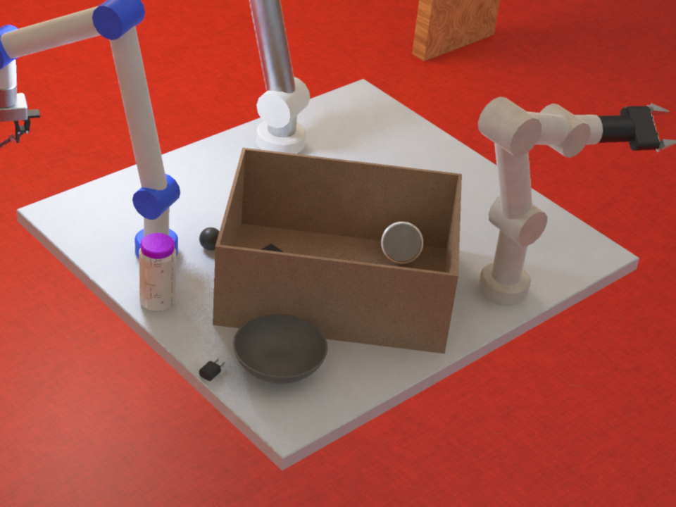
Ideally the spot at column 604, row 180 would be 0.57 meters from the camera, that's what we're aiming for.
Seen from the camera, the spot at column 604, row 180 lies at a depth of 4.15 meters.
